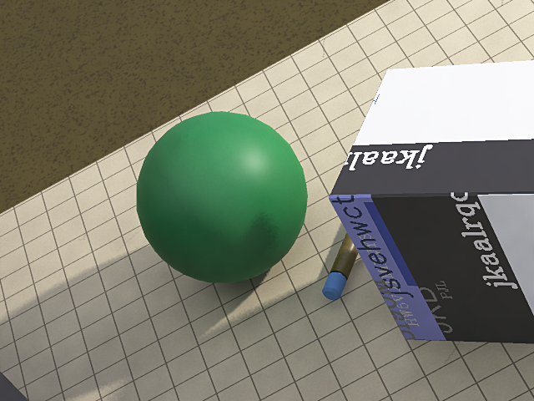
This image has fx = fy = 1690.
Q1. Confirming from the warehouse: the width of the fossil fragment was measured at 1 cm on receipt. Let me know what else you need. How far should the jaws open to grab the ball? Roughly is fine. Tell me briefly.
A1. About 7 cm across.

